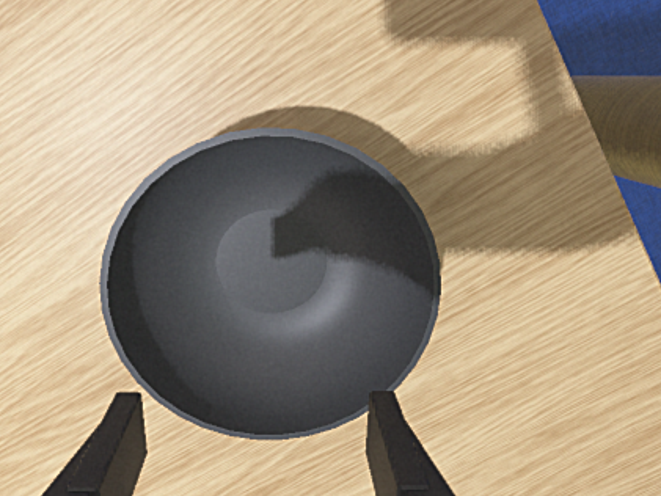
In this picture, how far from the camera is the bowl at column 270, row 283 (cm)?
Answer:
24.2 centimeters
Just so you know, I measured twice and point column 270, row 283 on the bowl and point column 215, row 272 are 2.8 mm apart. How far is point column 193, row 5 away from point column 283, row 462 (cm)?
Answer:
24.7 centimeters
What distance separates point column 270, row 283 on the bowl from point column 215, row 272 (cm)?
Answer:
Roughly 2.8 centimeters. The 2.8 mm figure must have the wrong number or unit.
